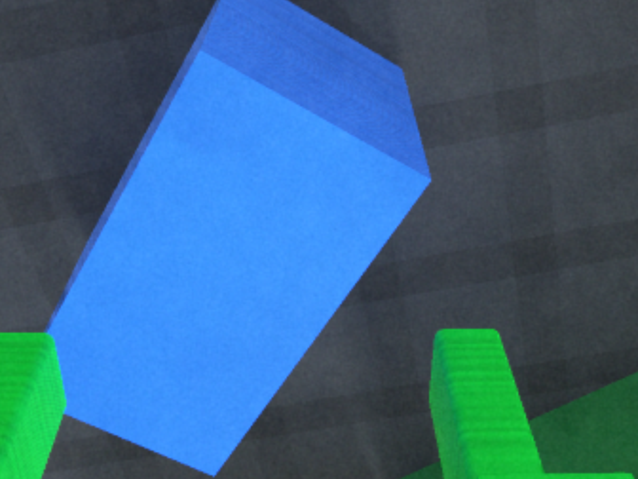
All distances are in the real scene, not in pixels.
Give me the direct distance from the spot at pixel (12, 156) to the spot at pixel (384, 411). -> approx 13.2 cm
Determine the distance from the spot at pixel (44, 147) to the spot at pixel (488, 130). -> About 11.5 cm.
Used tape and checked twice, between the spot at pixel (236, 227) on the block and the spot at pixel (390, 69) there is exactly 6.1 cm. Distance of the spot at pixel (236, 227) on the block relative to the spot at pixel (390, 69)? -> I get 6.1 cm.
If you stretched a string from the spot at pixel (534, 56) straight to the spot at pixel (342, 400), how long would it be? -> Straight line: 10.9 cm.
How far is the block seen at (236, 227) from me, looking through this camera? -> Depth: 14.6 cm.
